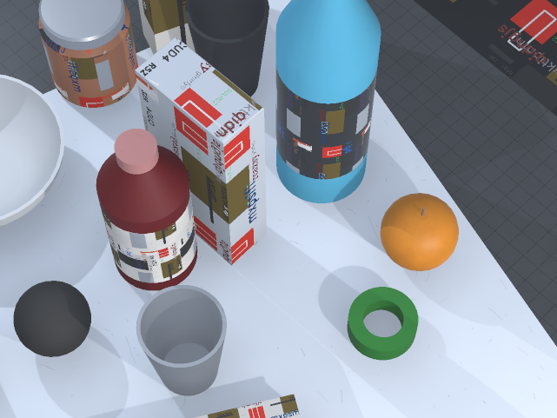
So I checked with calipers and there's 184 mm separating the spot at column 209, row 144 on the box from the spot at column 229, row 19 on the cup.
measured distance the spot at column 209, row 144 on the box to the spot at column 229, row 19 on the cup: 184 mm
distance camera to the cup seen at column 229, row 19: 879 mm
